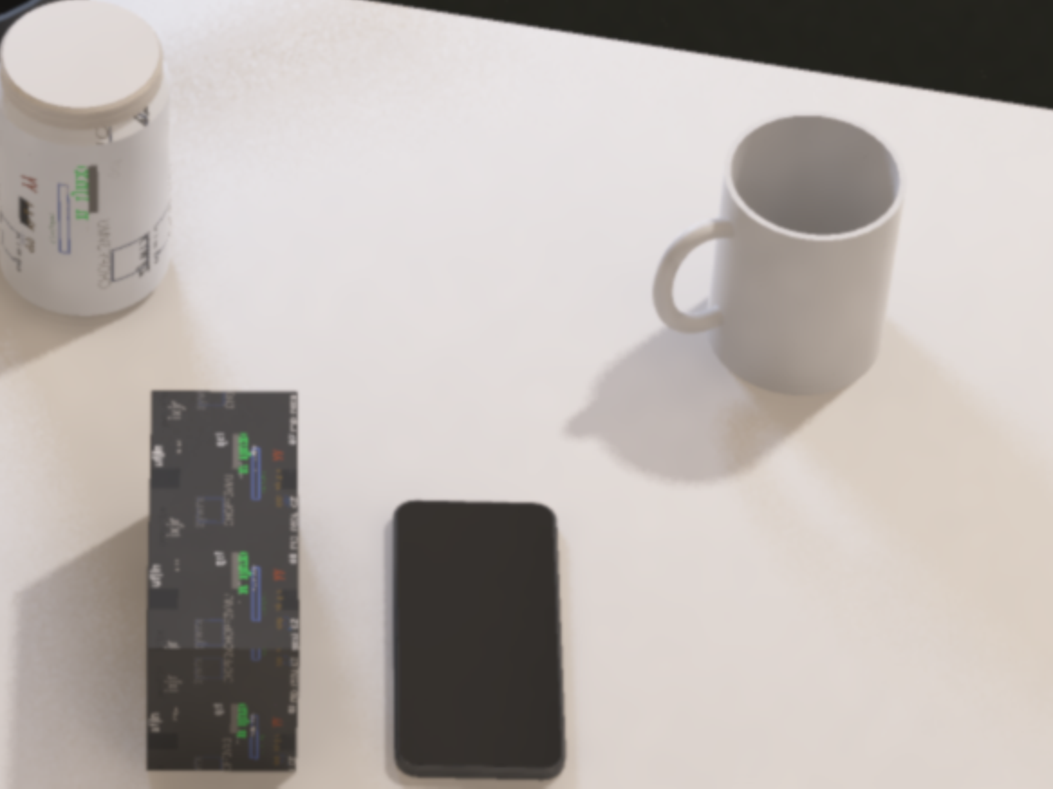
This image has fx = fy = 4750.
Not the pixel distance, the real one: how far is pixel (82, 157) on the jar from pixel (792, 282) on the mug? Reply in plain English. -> Approximately 0.34 m.
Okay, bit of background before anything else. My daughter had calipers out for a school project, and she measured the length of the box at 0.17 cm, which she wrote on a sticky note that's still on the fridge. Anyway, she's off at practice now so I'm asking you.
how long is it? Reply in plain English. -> Roughly 0.17 m. The 0.17 cm figure must have the wrong number or unit.
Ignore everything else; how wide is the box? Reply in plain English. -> It measures about 0.07 m.
